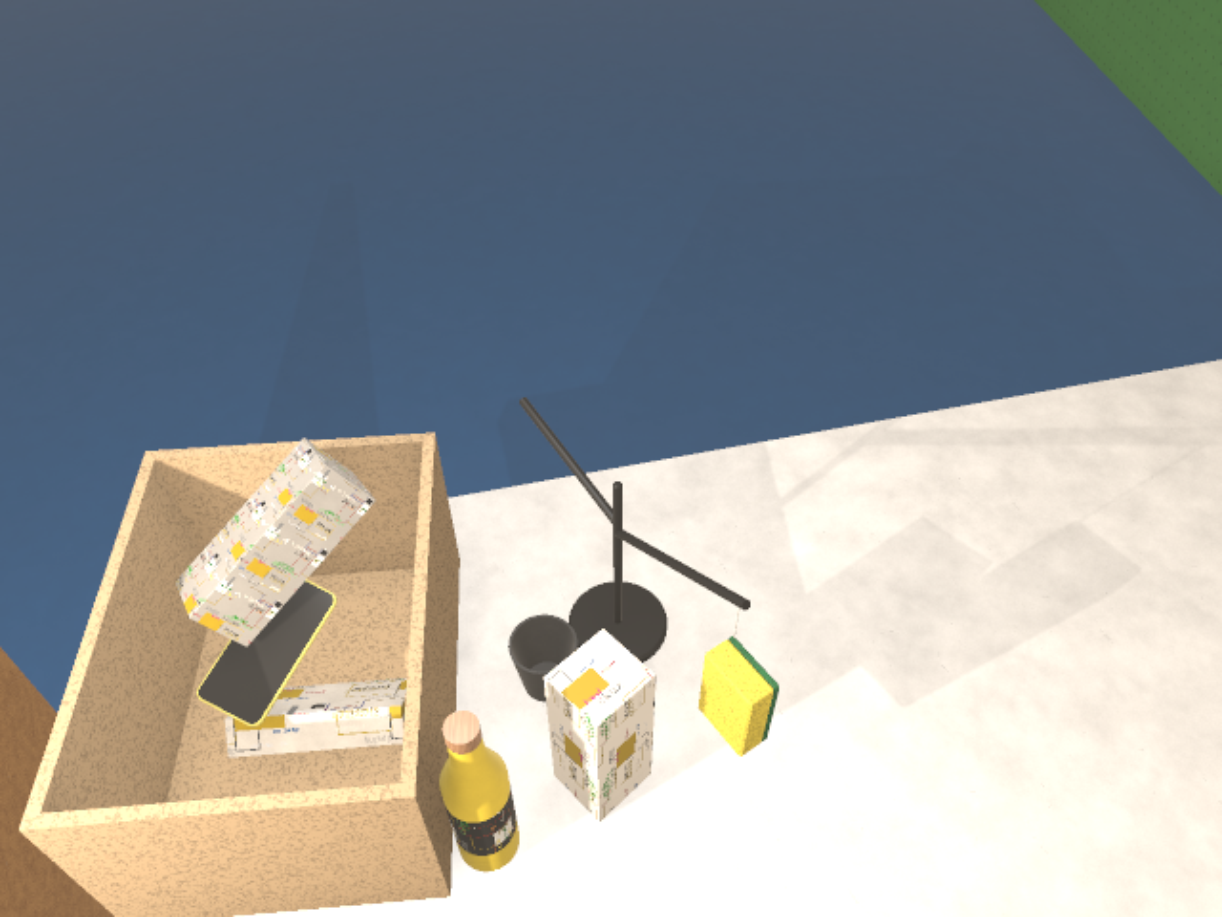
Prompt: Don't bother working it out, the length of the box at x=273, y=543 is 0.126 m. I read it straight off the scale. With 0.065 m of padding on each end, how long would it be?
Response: 0.256 m

